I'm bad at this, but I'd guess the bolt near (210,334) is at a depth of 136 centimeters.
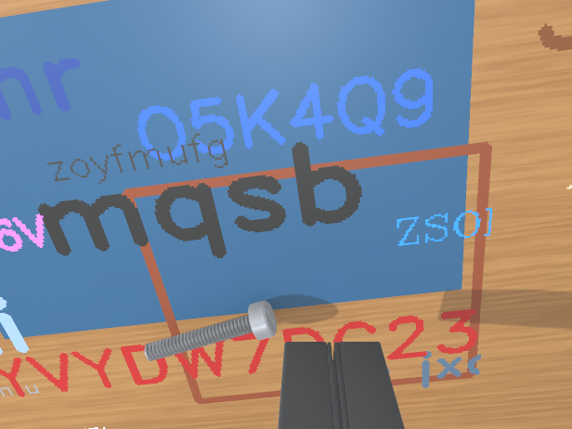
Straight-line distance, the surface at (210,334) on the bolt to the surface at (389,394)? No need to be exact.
5 centimeters
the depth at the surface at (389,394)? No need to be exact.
10 centimeters
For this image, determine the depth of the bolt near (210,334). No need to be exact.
13 centimeters
